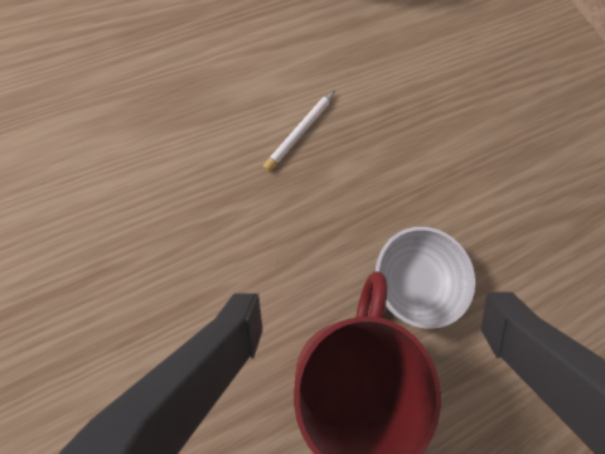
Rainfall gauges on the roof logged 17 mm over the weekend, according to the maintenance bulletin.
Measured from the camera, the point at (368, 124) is 365 mm away.
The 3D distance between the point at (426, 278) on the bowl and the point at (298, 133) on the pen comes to 187 mm.
